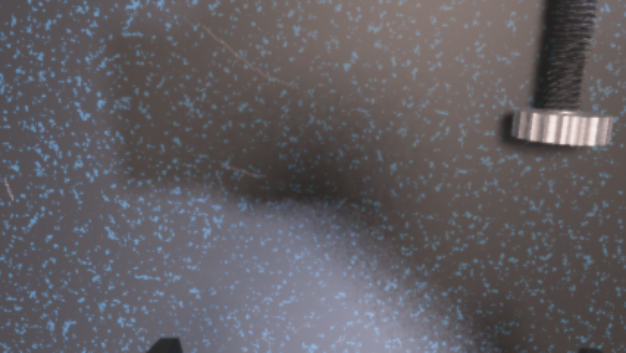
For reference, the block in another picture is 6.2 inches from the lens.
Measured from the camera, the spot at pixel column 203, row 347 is 7 inches away.
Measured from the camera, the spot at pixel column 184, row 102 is 7 inches away.
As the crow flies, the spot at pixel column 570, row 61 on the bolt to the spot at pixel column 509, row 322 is 3 inches.
